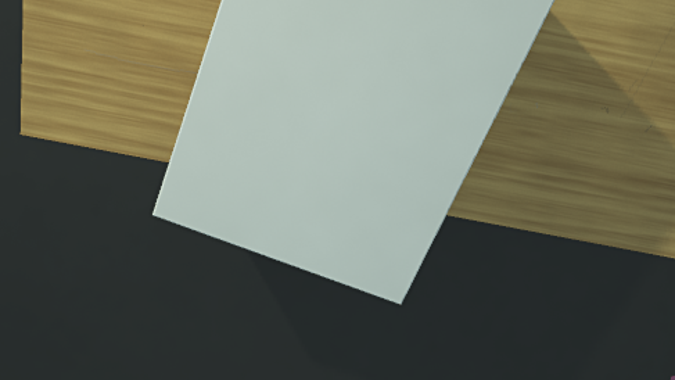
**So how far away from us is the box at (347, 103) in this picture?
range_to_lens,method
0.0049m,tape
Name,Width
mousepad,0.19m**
Roughly 0.276m. The 0.0049m figure must have the wrong number or unit.

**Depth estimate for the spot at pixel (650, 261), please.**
0.383m

